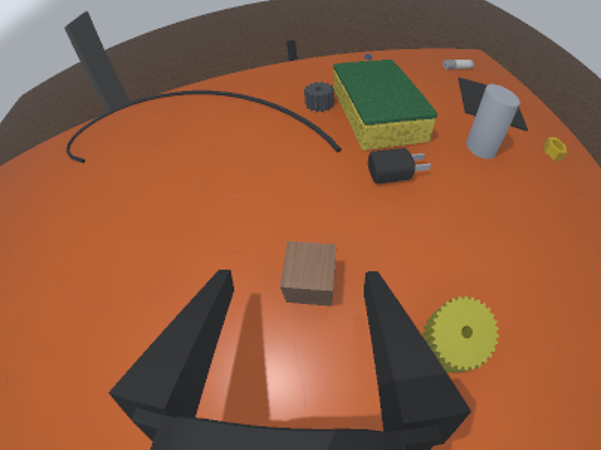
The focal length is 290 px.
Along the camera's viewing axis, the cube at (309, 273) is 17.1 cm out.
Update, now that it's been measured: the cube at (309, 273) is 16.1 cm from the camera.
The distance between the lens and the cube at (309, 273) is 16.1 cm.
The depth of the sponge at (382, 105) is 22.9 cm.
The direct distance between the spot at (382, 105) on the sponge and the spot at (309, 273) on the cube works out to 15.9 cm.
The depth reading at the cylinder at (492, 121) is 20.1 cm.
